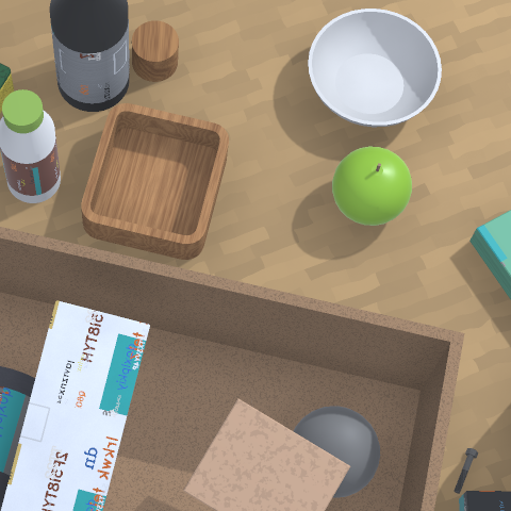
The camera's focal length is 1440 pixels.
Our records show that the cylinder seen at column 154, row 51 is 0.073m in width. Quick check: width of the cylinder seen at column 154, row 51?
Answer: 0.073m
